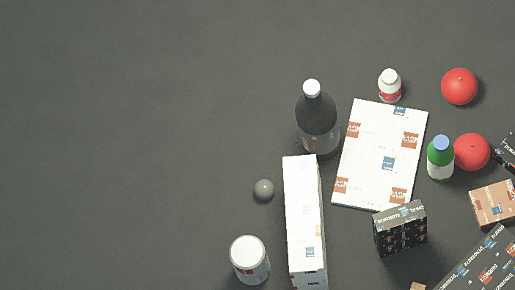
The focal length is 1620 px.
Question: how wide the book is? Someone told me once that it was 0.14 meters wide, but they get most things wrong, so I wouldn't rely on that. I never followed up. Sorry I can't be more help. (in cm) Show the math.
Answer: Depth ≈ 312.5 cm
Edges: (343, 150), (417, 165)
Size in pixels = √((417 − 343)² + (165 − 150)²) = 76 px
Real size = depth × size in pixels ÷ focal length = 312.5 × 76 ÷ 1620 = 14.7 cm
